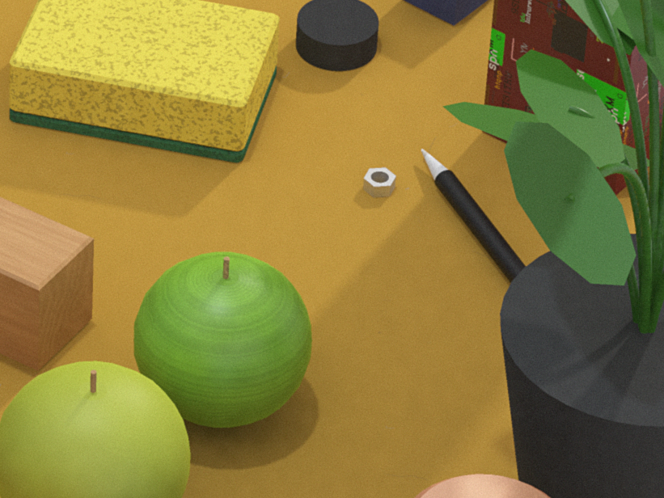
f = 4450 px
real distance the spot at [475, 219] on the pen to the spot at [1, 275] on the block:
0.23 m
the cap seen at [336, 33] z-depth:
2.08 m
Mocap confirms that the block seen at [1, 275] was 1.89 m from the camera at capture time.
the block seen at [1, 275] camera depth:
1.89 m
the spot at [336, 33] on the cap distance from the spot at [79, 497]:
0.38 m
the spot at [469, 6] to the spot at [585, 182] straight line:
0.48 m
